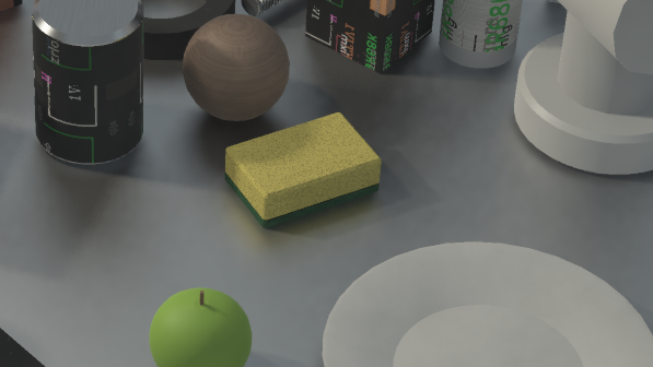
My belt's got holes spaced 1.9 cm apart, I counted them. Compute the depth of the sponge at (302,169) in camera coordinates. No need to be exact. approximately 162 cm
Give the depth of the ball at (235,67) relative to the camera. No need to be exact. approximately 165 cm
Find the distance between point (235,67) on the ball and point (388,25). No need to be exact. approximately 13 cm
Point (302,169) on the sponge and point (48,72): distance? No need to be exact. approximately 18 cm
